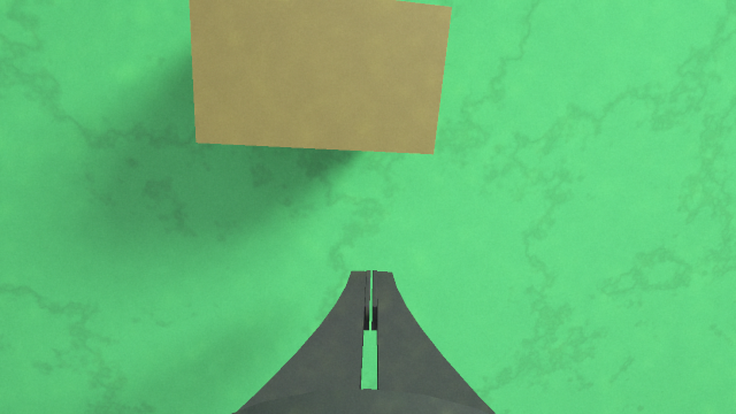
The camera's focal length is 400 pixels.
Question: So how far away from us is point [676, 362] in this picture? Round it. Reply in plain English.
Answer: Measured from the camera, point [676, 362] is 22 centimeters away.

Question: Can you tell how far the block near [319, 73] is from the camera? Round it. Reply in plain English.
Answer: The camera is separated from the block near [319, 73] by 9 centimeters.

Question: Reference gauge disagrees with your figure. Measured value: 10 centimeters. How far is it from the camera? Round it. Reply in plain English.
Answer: The distance between the lens and the block near [319, 73] is 10 centimeters.

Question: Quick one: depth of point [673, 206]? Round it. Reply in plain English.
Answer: The range from the camera to point [673, 206] is 20 centimeters.

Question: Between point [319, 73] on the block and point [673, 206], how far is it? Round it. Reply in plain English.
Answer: A string stretched from point [319, 73] on the block to point [673, 206] would measure 20 centimeters.

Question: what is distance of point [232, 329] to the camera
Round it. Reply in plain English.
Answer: The camera sees point [232, 329] at a depth of 18 centimeters.

